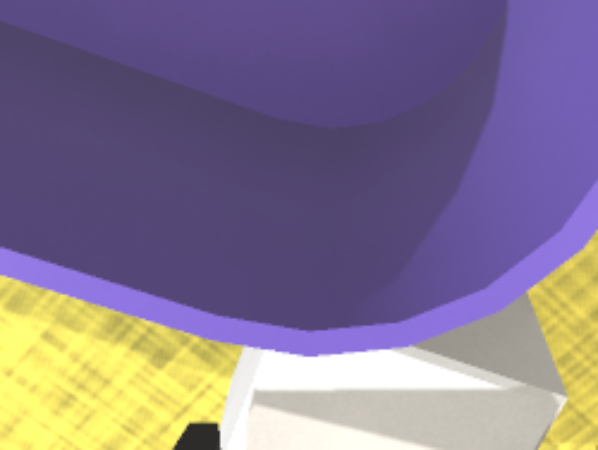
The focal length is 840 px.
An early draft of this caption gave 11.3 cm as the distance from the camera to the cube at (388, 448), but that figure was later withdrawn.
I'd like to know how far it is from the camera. 13.1 cm, roughly.
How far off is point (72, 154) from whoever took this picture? Roughly 11.2 cm.
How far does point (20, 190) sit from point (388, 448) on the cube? That's roughly 6.9 cm.
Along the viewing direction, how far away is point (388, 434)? Its depth is about 13 cm.
